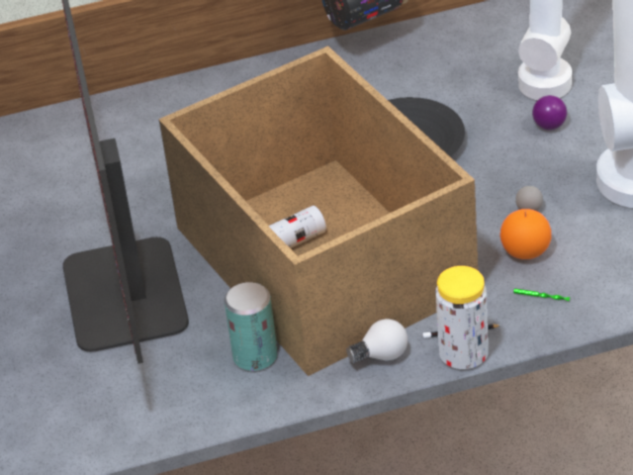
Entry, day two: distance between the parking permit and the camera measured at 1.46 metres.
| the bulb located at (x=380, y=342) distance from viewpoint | 2.87 metres |
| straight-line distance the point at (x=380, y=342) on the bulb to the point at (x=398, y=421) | 1.19 metres |
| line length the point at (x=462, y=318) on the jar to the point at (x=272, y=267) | 0.28 metres |
